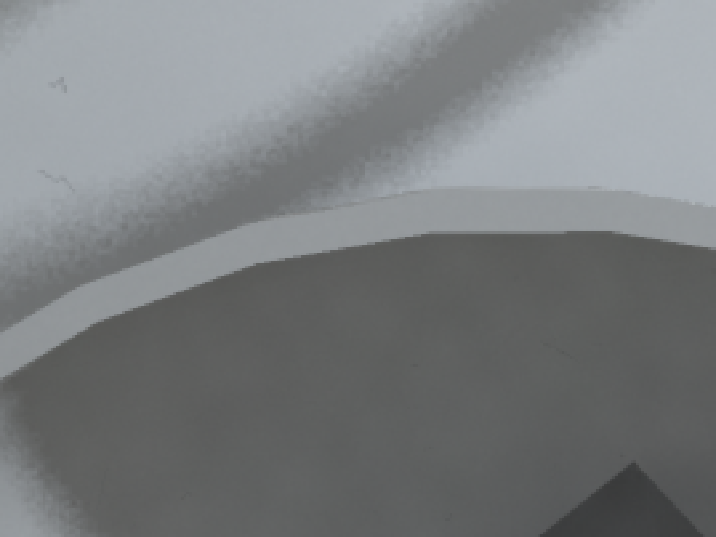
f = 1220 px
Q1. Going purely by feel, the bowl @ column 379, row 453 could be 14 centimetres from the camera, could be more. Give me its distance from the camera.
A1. approximately 14.1 centimetres

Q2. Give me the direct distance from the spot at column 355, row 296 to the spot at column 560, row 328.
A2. approximately 2.2 centimetres

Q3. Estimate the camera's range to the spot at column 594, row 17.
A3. approximately 13.3 centimetres

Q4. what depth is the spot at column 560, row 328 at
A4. approximately 12.5 centimetres

